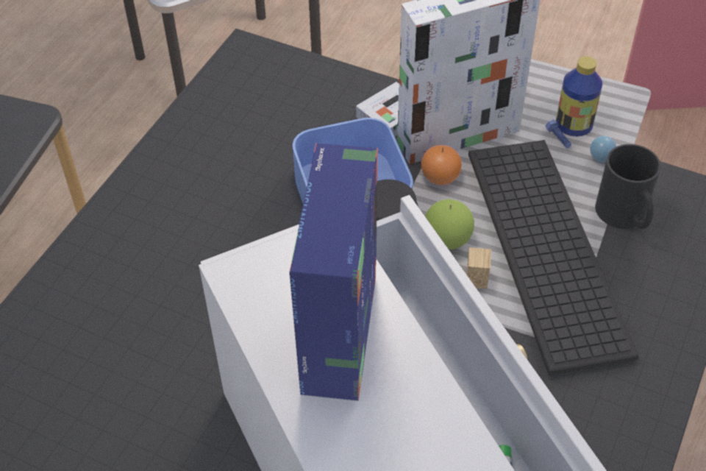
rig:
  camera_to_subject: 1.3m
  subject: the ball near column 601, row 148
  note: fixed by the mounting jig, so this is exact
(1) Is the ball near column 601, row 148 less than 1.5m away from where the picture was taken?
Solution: yes
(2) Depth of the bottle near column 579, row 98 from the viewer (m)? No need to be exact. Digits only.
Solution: 1.3
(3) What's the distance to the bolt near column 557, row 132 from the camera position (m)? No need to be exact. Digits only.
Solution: 1.3
